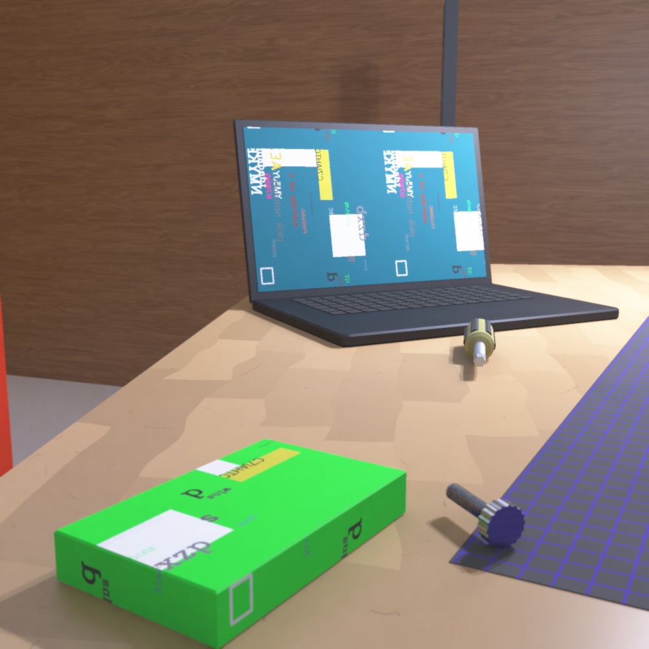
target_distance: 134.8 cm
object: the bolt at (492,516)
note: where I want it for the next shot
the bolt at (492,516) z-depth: 32.6 cm
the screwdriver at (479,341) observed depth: 66 cm
